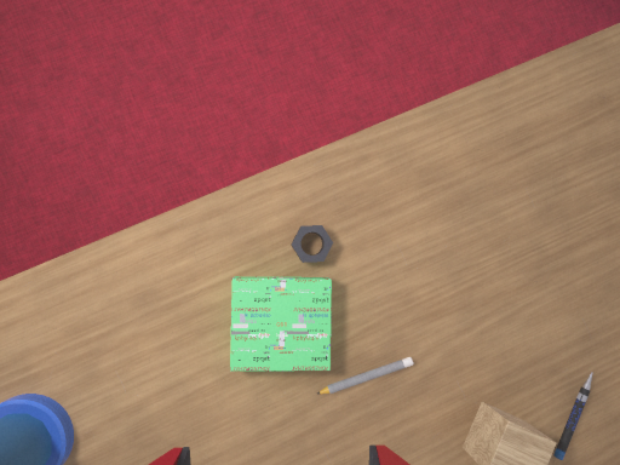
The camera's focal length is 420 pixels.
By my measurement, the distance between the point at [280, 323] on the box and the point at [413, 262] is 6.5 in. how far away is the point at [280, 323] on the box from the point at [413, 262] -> 6.5 in
